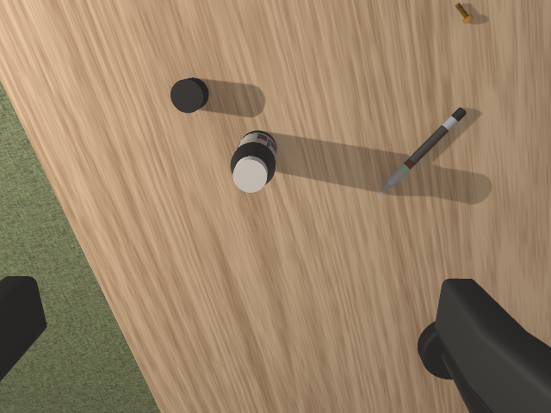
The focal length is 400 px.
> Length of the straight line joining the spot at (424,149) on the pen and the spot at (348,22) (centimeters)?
about 15.5 centimeters
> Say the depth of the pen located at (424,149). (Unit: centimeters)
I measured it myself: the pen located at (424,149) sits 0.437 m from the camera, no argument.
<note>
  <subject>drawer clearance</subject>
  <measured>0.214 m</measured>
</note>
43.7 centimeters
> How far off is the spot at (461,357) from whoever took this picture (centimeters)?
about 9.6 centimeters
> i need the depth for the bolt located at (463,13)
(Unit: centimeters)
about 39.2 centimeters
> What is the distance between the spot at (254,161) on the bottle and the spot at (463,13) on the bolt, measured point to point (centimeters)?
about 25.6 centimeters
